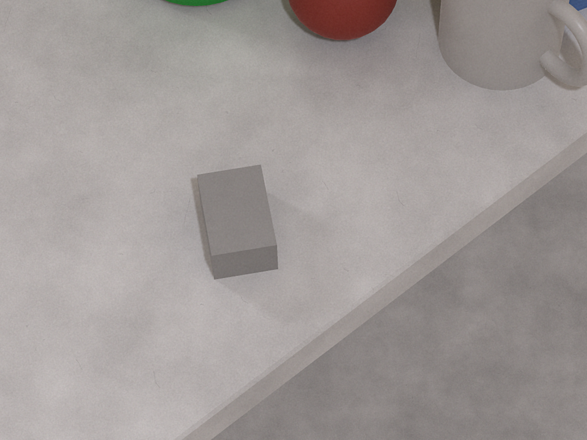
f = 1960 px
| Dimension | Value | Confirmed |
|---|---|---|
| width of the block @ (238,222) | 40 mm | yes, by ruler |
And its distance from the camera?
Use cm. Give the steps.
Actual size = 4.0 cm, as given
Edge pixels: (205, 227), (270, 215)
Apparent size = √((270 − 205)² + (227 − 215)²) = 66 px
Depth = focal length × actual size / apparent size = 1960 × 4.0 / 66 = 118.8 cm
